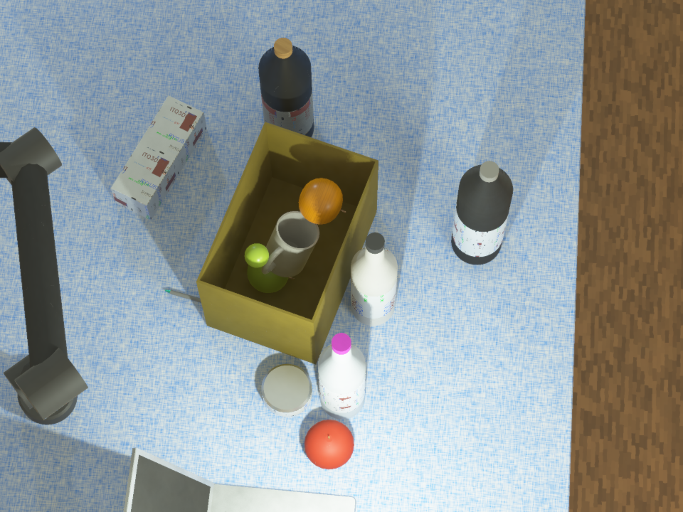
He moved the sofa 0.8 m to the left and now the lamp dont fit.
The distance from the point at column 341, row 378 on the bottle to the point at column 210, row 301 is 0.3 m.
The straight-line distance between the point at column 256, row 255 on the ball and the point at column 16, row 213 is 0.4 m.
